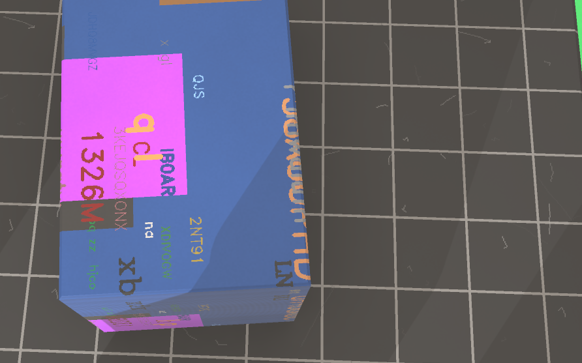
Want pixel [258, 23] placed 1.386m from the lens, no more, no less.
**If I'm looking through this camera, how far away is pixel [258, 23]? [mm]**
226

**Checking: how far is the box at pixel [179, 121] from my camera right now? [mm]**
216

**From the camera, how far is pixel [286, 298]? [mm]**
224

